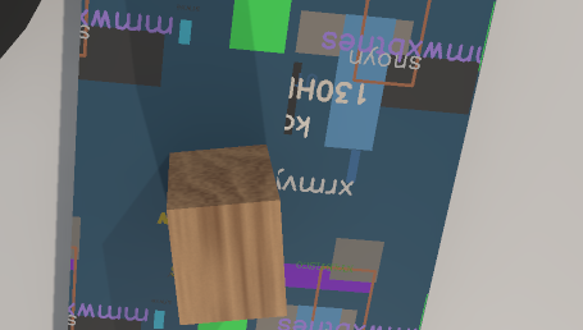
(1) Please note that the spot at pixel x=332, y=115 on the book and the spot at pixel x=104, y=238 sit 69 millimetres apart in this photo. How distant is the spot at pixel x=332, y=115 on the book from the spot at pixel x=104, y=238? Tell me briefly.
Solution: Using the given value, 69 millimetres.
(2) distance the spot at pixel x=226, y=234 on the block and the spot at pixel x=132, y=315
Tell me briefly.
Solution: I get 61 millimetres.
